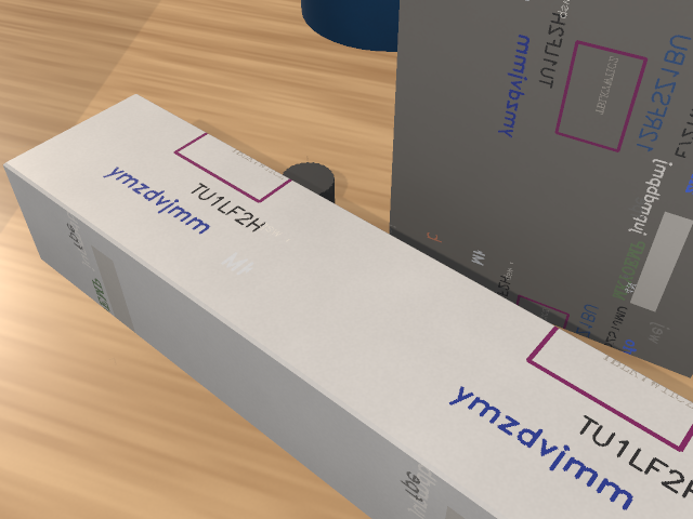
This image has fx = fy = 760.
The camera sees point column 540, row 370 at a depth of 16 centimeters.
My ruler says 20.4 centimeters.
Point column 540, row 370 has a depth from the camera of 20.4 centimeters.
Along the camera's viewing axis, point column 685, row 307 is 24.3 centimeters out.
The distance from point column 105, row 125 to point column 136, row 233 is 6.4 centimeters.
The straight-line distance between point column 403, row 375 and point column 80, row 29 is 33.4 centimeters.
